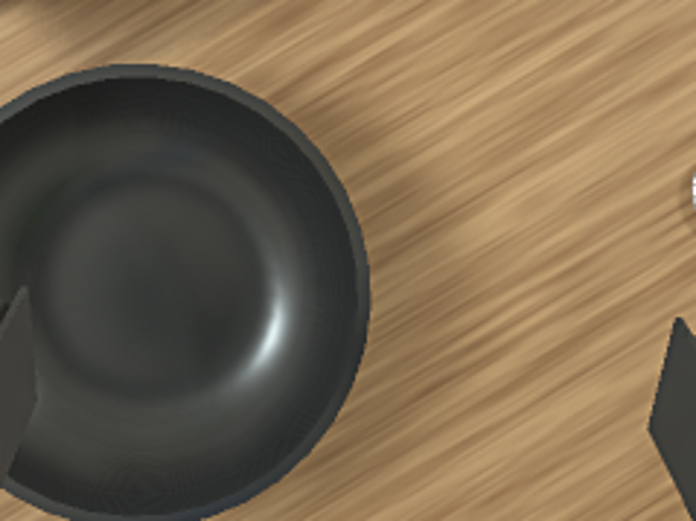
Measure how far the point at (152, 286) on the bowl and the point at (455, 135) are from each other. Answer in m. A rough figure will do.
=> 0.08m.
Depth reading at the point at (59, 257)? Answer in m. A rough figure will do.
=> 0.23m.
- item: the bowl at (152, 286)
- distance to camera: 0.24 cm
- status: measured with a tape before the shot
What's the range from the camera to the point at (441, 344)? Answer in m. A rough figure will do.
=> 0.25m.
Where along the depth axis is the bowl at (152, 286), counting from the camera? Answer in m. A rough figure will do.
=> Roughly 0.24m. The 0.24 cm figure must have the wrong number or unit.
